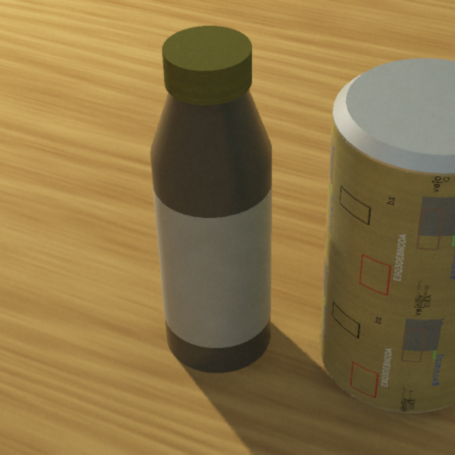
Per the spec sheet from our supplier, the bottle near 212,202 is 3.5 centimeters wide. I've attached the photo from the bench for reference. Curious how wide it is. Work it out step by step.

Actual span = 3.5 cm (your figure)
No estimate is needed, so the answer is 3.5 cm.
